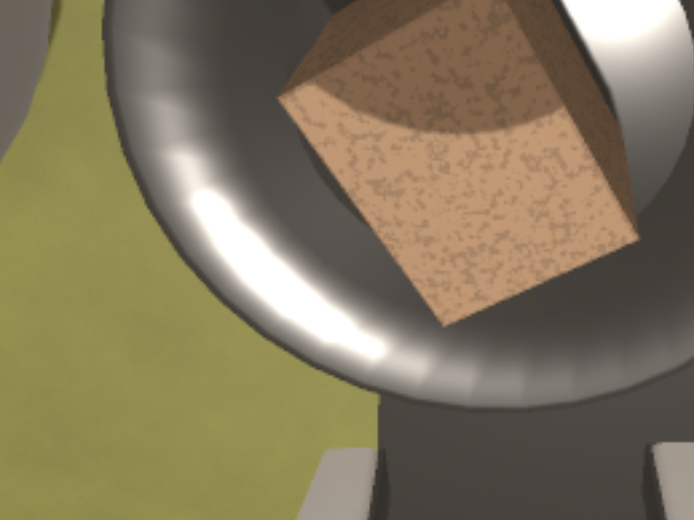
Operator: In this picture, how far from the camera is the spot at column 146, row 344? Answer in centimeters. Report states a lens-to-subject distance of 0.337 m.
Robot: 33.7cm.
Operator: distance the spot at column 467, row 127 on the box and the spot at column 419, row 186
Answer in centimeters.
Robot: 1.8cm.
